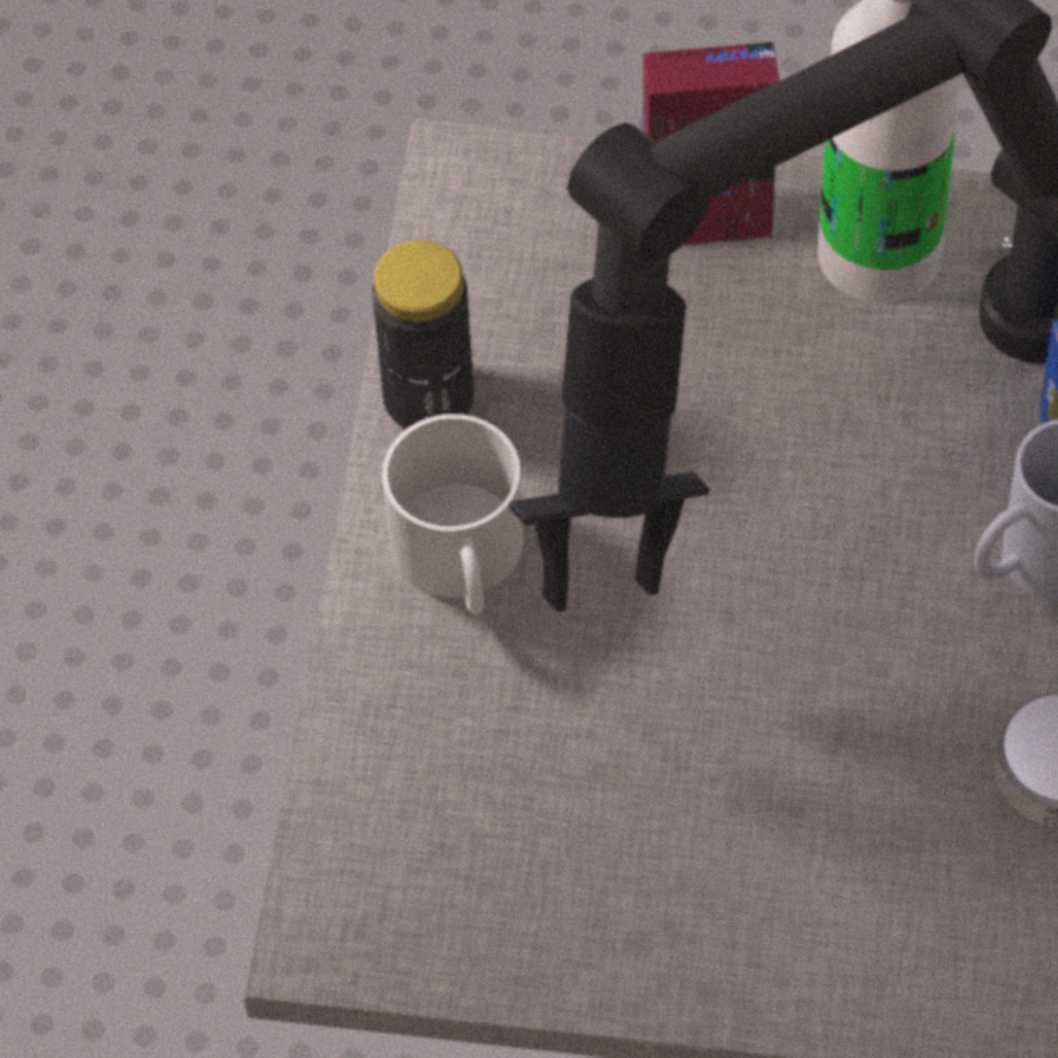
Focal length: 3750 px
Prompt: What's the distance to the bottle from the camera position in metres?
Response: 2.51

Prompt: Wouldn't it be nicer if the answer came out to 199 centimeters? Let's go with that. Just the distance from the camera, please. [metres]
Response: 2.51

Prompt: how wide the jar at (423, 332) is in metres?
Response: 0.06

